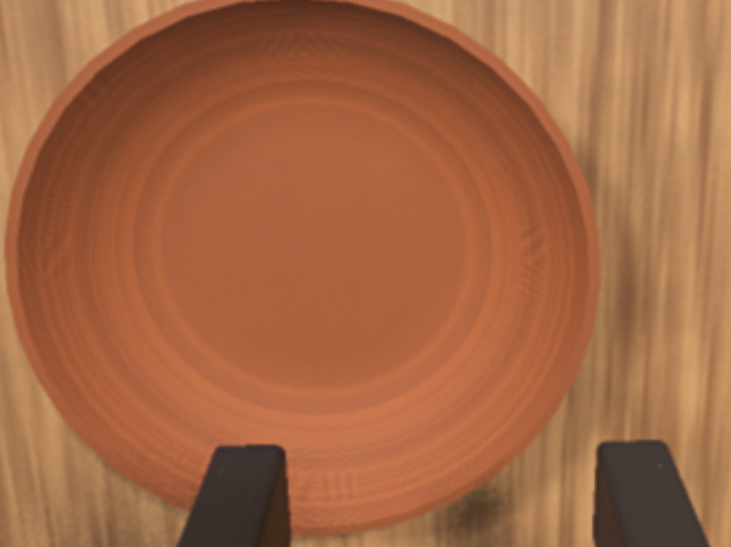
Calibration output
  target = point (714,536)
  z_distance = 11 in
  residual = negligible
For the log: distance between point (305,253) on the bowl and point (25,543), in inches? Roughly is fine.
Approximately 5 in.
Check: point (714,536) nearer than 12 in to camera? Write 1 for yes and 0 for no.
1
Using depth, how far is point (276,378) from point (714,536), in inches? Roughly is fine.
Approximately 5 in.
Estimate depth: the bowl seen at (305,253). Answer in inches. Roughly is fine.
Approximately 10 in.
